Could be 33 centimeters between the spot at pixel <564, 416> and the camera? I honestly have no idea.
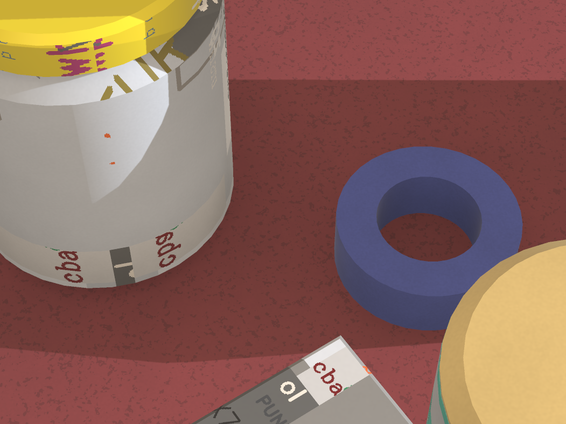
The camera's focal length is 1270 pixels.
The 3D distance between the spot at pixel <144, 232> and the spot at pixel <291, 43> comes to 12 centimeters.
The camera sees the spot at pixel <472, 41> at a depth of 46 centimeters.
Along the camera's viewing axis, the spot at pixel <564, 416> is 23 centimeters out.
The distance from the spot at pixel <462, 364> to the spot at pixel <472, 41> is 24 centimeters.
